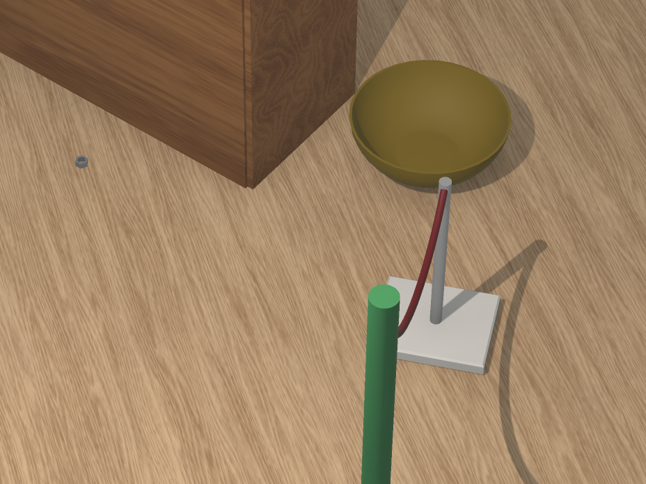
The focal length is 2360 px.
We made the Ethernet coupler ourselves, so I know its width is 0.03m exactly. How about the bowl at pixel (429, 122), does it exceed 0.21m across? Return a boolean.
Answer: false
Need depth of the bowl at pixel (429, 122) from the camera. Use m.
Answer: Measured from the camera, the bowl at pixel (429, 122) is 2.65m away.
